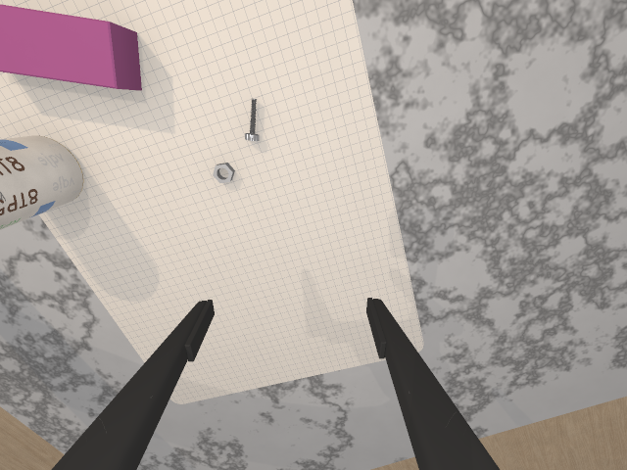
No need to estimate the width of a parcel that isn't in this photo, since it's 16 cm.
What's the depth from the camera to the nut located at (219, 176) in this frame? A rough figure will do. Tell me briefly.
33 cm.
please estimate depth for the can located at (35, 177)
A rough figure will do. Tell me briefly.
Roughly 27 cm from the viewpoint.
